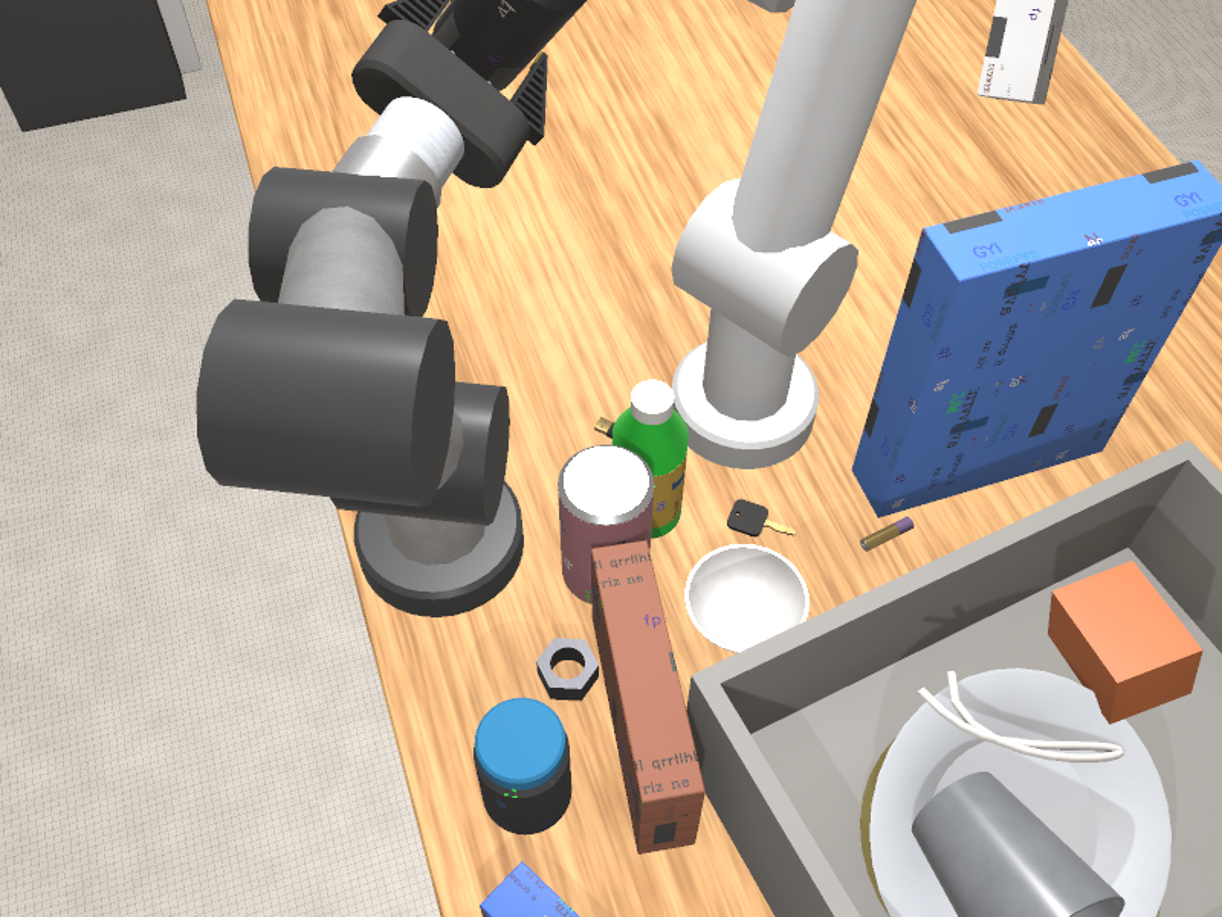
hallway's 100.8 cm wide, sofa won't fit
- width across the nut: 4.3 cm
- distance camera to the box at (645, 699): 75.8 cm
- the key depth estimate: 94.8 cm
